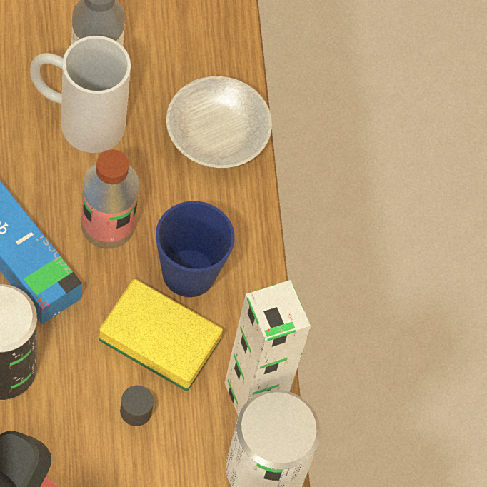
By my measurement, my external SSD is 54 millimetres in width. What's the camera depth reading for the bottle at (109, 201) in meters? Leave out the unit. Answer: 1.75
